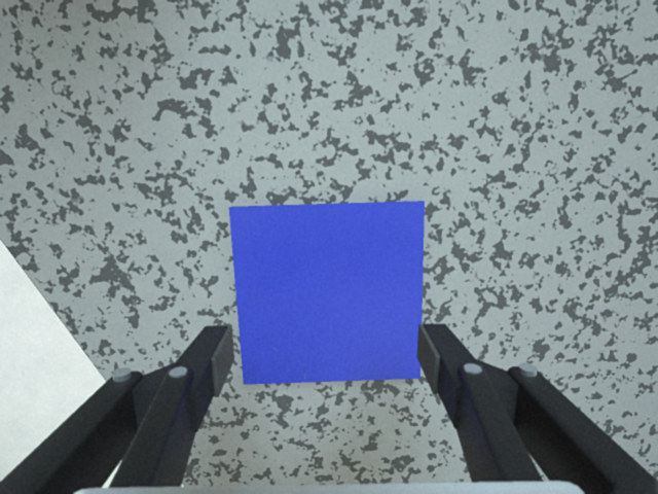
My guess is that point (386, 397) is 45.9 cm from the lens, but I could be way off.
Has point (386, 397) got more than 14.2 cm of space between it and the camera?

yes

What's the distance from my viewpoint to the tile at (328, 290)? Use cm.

20 cm

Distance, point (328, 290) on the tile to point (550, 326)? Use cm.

11.8 cm

